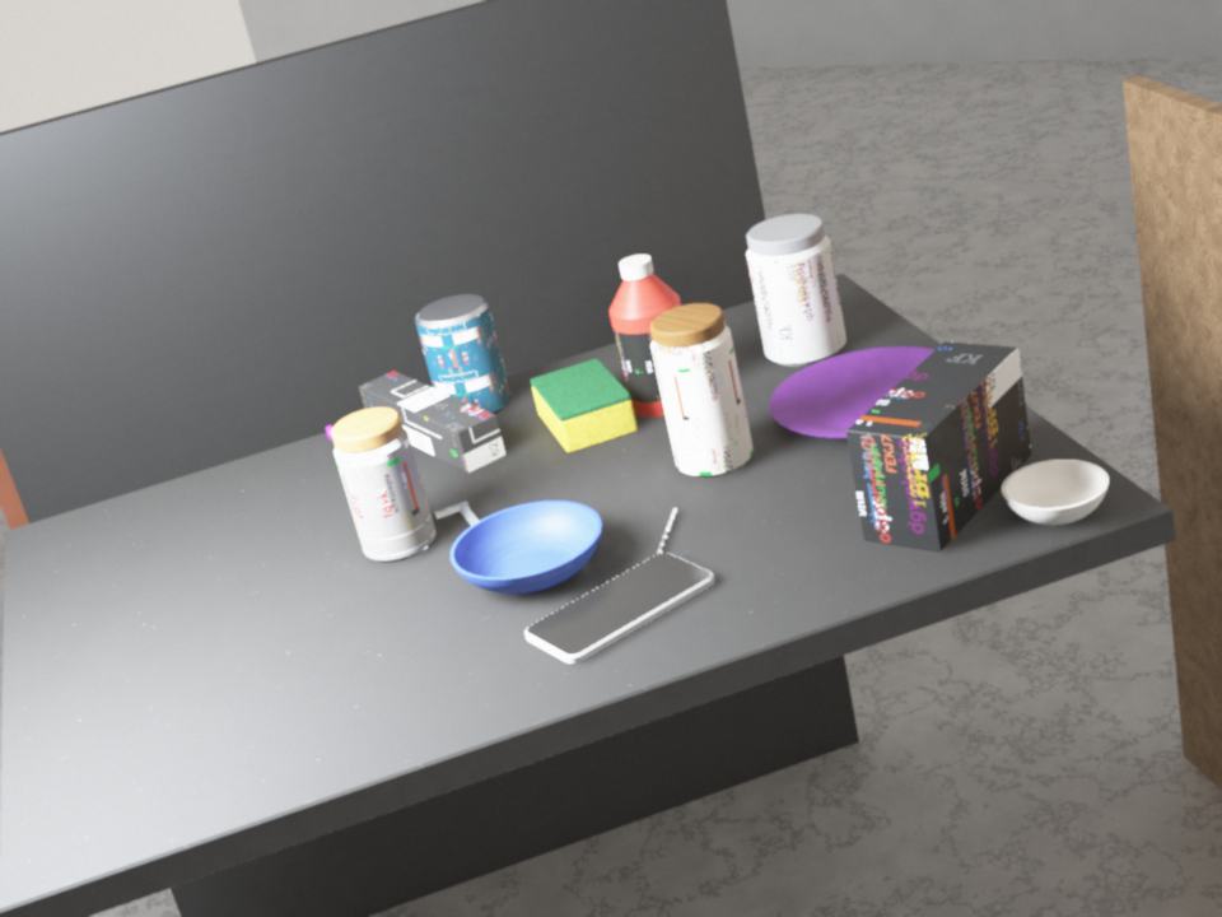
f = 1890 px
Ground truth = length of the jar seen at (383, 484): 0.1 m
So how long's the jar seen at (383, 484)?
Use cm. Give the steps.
Physical size = 10.0 cm (your figure)
Answer: 10.0 cm
